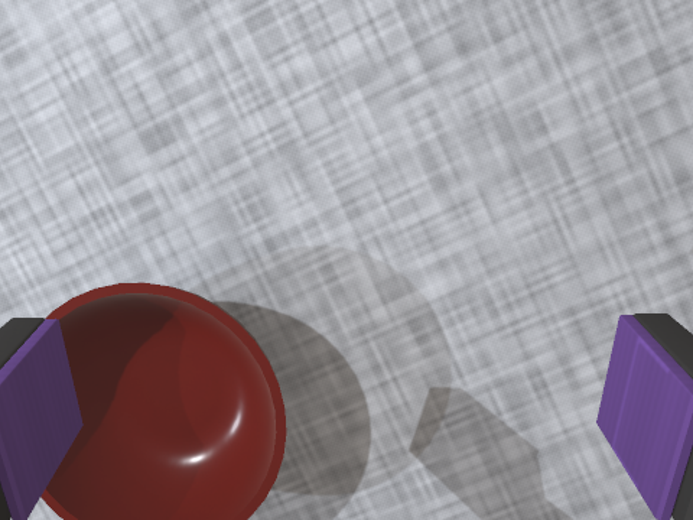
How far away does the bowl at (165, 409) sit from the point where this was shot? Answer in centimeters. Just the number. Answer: 19.4
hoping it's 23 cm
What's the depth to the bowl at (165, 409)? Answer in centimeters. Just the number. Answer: 19.4
